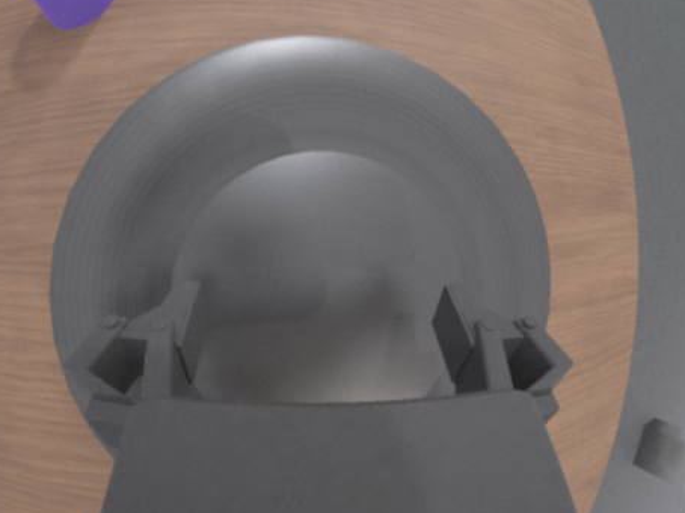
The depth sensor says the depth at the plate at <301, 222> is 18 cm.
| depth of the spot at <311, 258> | 18.2 cm |
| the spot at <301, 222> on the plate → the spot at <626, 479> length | 318.2 cm |
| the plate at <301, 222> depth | 18 cm |
